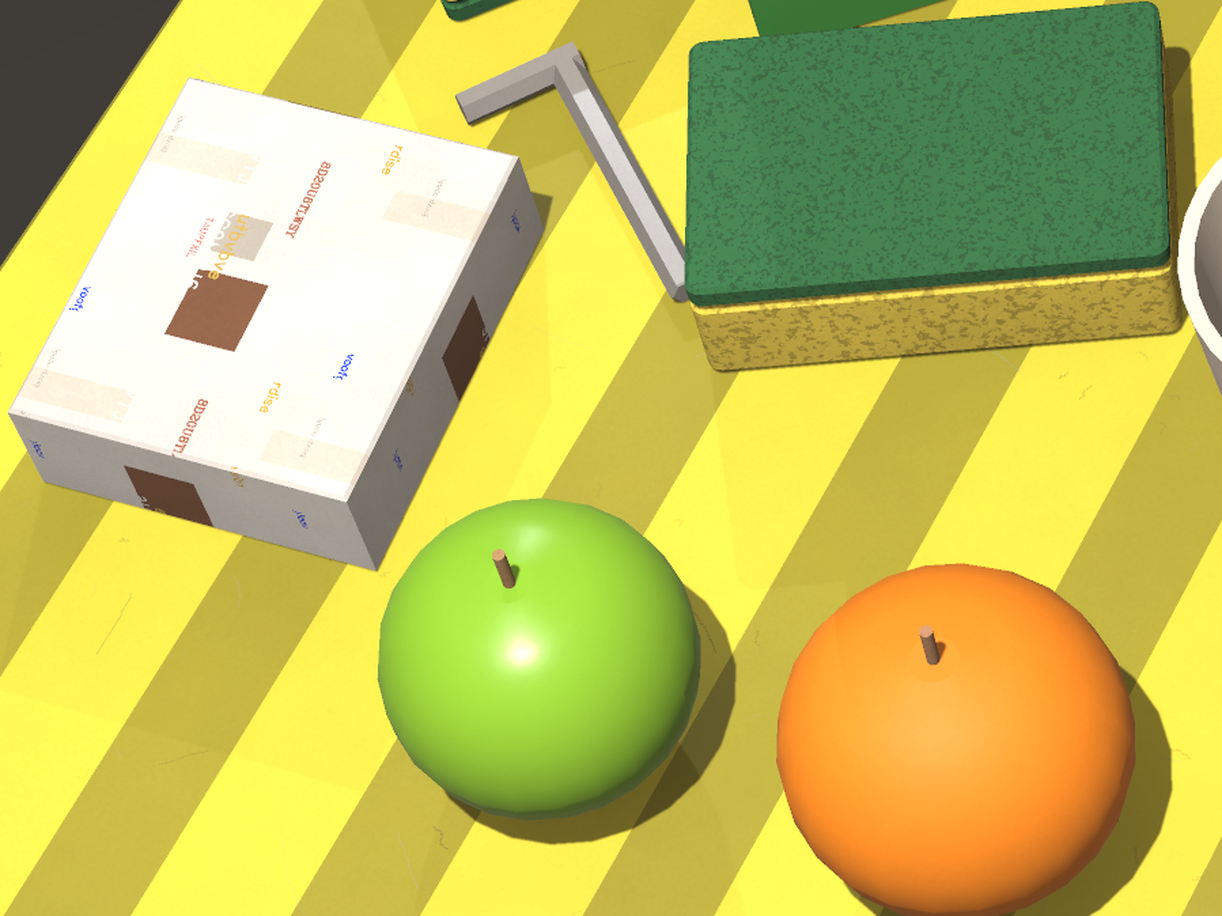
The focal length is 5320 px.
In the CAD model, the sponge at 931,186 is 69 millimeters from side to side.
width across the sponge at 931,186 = 69 millimeters
